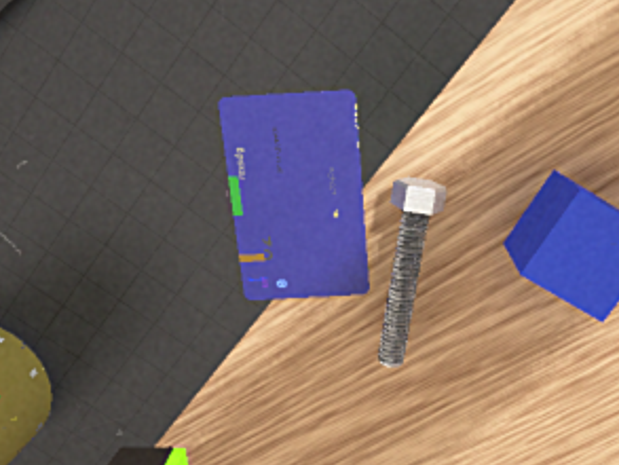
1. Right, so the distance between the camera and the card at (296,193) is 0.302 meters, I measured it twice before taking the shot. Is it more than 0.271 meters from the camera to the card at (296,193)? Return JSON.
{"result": true}
